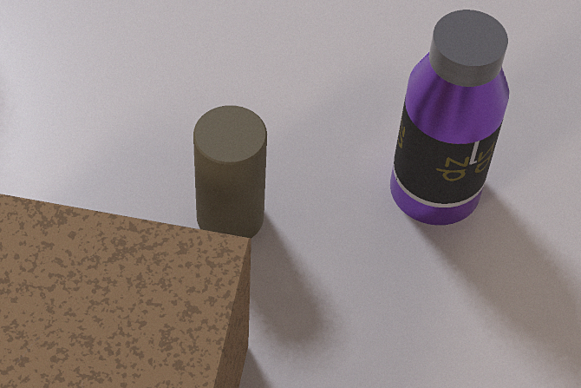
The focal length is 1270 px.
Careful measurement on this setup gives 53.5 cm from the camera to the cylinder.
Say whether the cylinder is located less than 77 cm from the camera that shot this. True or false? true
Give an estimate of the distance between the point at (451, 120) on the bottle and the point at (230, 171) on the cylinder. The segment joining the point at (451, 120) on the bottle and the point at (230, 171) on the cylinder has a length of 9.4 cm.
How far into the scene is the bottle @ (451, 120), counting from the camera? The distance between the lens and the bottle @ (451, 120) is 52.6 cm.
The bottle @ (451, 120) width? The width across the bottle @ (451, 120) works out to 4.2 cm.
